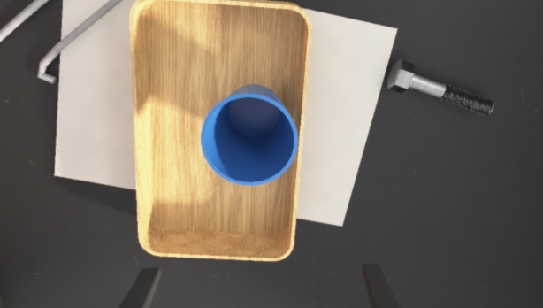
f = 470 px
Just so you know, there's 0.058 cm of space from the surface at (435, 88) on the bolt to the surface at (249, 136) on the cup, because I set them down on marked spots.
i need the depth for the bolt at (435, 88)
~42.6 cm
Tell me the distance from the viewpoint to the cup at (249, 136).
~45.4 cm
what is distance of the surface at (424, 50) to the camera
~43.4 cm
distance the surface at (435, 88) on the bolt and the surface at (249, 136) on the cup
About 17.7 cm, going by the photo. Is 0.058 cm a typo?
